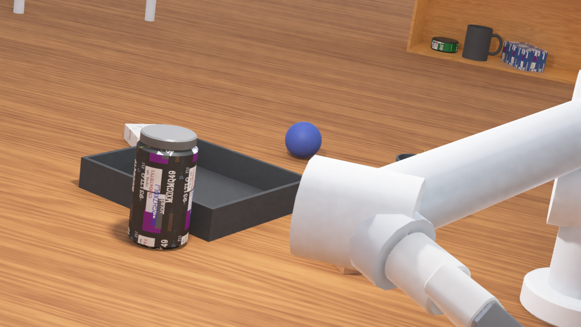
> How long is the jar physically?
Around 0.16m
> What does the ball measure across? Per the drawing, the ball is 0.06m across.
0.06m
